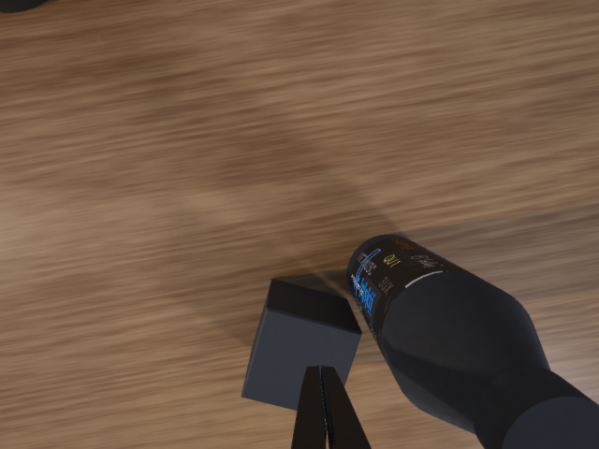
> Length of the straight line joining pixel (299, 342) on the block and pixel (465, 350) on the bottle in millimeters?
Around 97 mm
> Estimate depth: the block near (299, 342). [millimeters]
Around 185 mm
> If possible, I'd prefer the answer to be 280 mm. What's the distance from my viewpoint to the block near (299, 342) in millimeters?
Around 185 mm
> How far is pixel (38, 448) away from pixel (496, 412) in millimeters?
Around 314 mm
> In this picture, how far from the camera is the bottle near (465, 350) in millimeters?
Around 108 mm
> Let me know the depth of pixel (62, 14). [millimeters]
Around 209 mm
